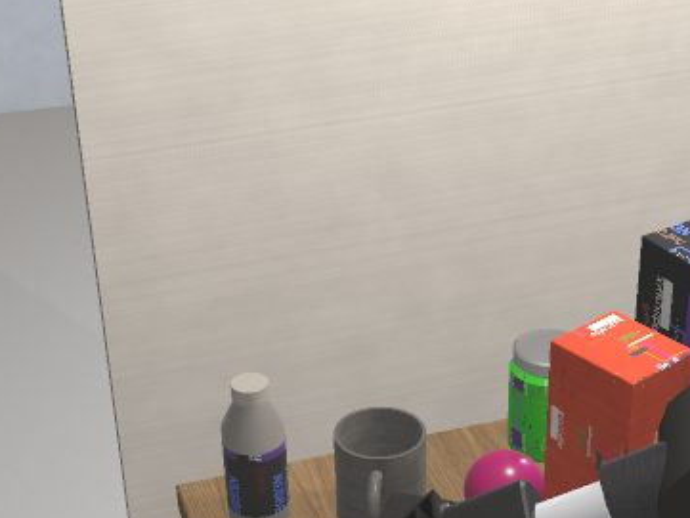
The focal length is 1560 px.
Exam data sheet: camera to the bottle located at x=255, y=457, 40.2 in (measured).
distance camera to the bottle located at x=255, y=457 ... 40.2 in
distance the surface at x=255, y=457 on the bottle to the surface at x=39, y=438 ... 61 in
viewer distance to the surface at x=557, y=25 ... 52.2 in
